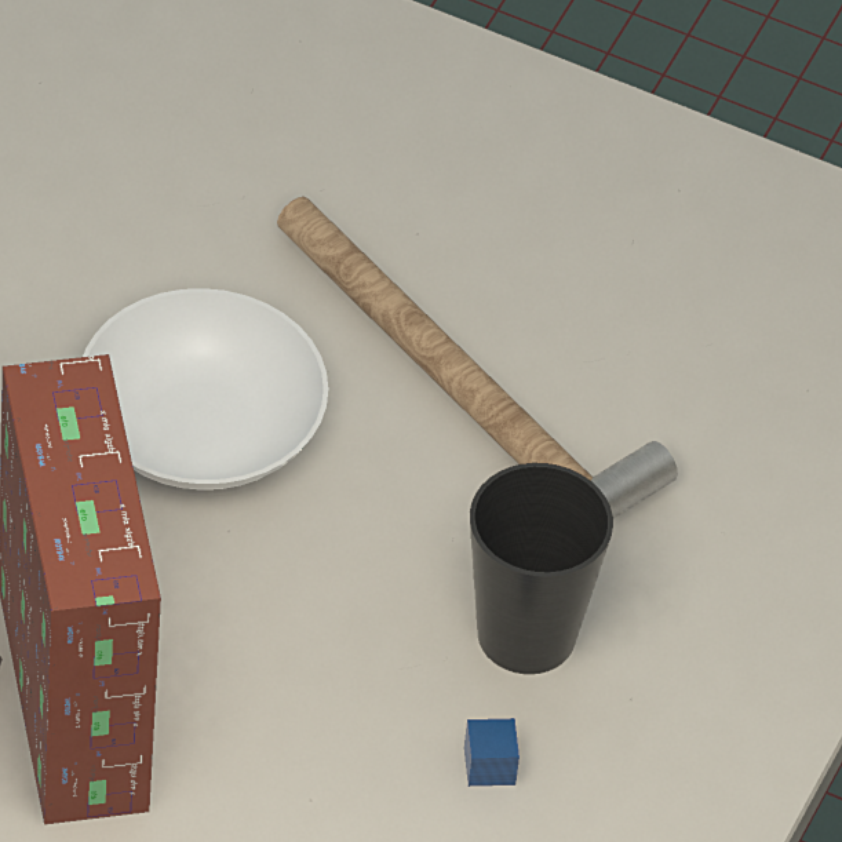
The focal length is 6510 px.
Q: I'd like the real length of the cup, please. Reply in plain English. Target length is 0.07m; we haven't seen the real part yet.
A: It measures roughly 0.12m.
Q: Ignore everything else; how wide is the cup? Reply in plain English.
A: roughly 0.07m
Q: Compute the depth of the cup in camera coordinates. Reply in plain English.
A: It's roughly 3.73m from the lens.
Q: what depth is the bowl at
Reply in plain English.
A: 3.84m or so.
